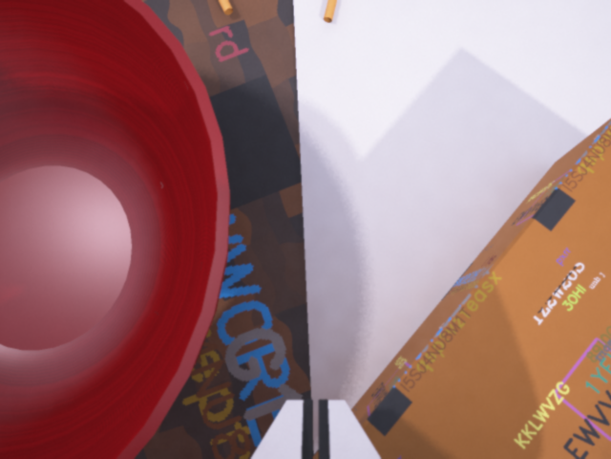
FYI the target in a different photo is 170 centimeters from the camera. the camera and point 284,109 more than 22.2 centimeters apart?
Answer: no
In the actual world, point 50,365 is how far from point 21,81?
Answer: 10.1 centimeters
